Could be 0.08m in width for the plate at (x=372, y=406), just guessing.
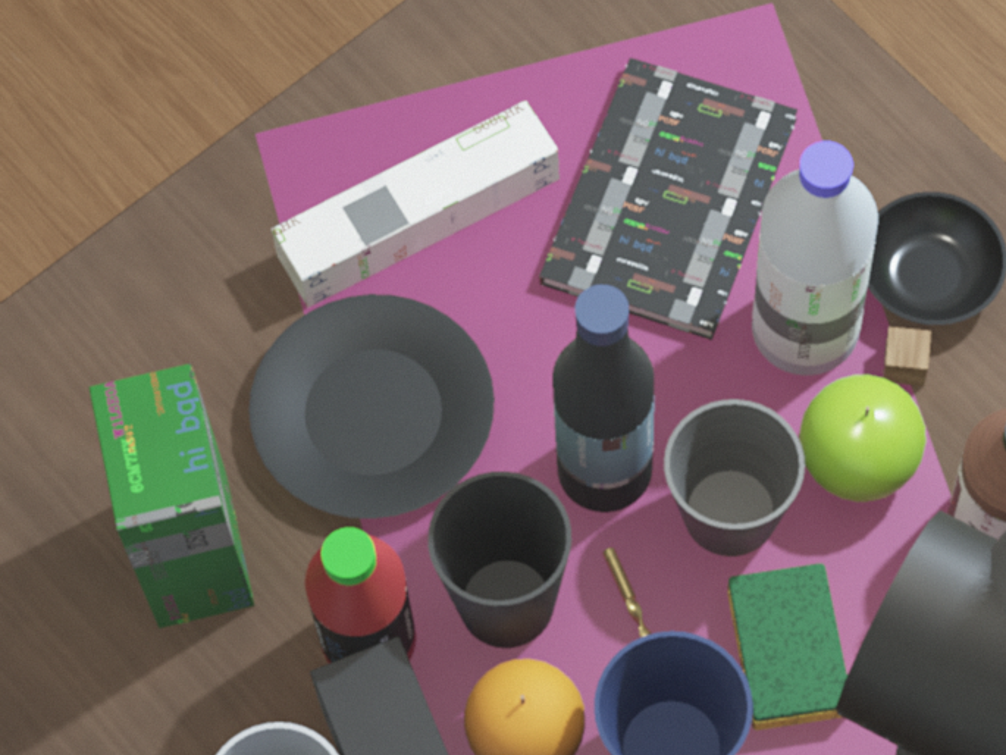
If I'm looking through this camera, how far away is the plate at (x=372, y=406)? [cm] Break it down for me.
Real span ≈ 15.4 cm
Edges: (250, 406), (494, 406)
Span in the image = 494 - 250 = 244 px
Focal length ≈ 2970 px
Distance = focal length × real span / span in the image = 2970 × 15.4 / 244 = 187.5 cm
